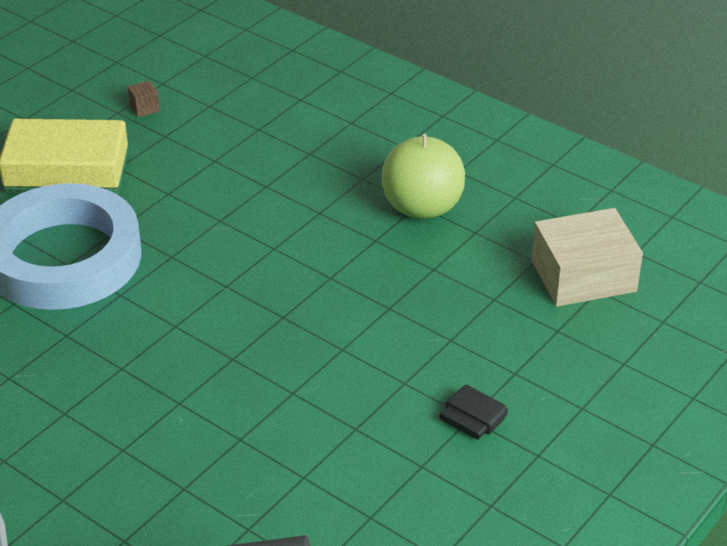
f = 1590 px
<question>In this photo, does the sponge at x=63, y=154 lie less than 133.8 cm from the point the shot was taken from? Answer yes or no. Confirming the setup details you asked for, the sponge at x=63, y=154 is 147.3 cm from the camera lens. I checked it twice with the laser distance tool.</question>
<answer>No</answer>
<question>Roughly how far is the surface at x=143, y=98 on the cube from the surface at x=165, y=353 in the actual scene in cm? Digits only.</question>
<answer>34.6</answer>
